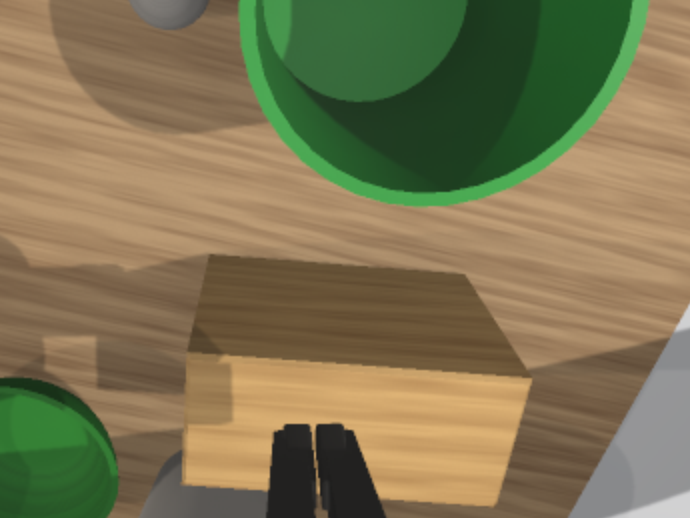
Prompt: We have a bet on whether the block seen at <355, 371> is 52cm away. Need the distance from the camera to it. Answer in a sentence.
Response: The camera is separated from the block seen at <355, 371> by 18.2cm.

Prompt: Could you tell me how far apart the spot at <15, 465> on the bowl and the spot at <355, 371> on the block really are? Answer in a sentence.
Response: The spot at <15, 465> on the bowl and the spot at <355, 371> on the block are 18.6cm apart.

